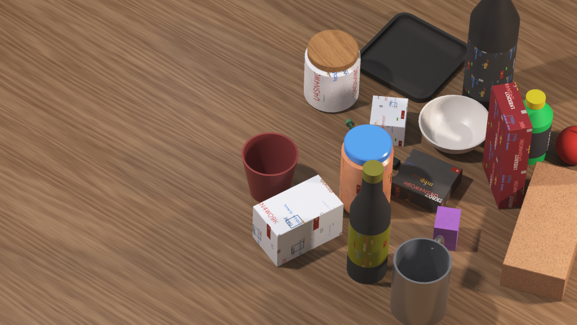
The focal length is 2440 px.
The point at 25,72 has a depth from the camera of 3.87 metres.
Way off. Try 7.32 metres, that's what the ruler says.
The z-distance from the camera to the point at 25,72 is 7.32 metres.
